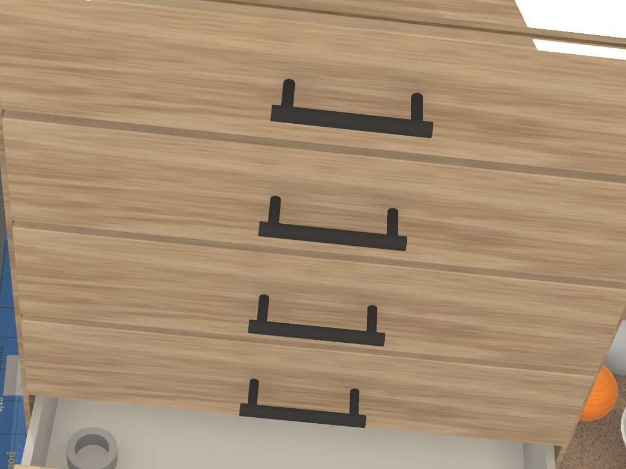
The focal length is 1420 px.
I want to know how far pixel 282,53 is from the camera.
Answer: 0.934 m
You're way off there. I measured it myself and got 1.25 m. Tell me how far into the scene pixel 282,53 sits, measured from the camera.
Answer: 1.25 m
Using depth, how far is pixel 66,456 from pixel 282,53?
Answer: 0.758 m
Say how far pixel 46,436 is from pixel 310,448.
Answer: 0.336 m
